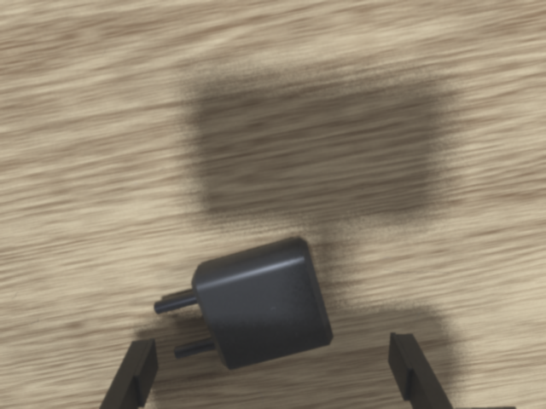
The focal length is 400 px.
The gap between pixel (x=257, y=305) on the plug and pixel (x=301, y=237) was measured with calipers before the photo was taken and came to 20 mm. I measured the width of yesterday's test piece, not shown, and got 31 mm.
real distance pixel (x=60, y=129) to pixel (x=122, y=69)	20 mm
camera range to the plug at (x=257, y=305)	94 mm
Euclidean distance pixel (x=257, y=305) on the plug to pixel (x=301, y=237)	20 mm
